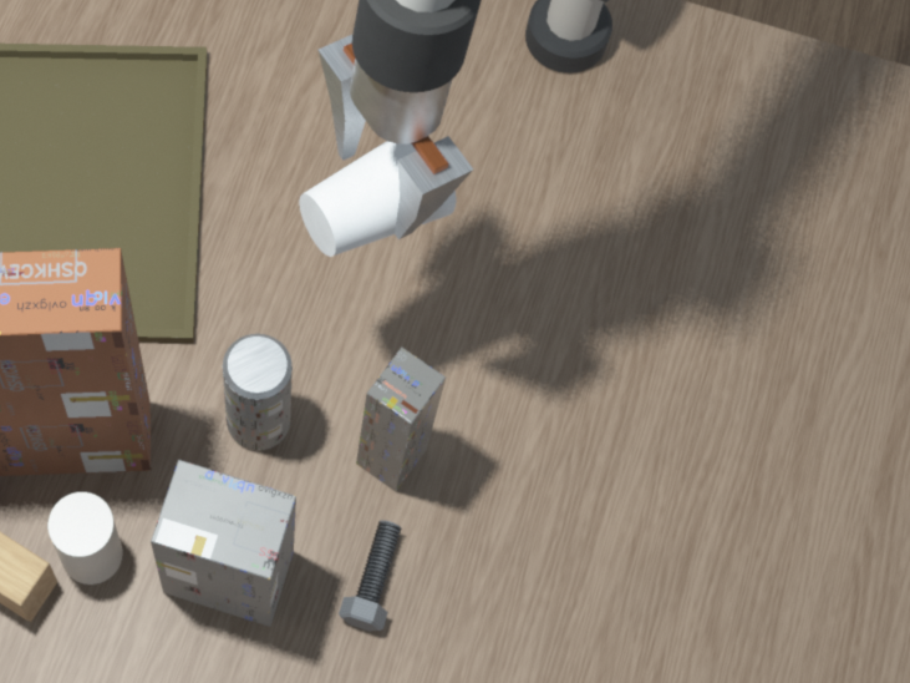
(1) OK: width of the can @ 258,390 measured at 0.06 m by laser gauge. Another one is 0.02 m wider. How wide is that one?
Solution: 0.08 m
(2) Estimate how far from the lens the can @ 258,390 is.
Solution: 1.55 m
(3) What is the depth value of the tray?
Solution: 1.83 m
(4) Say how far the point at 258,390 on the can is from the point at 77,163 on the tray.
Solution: 0.4 m
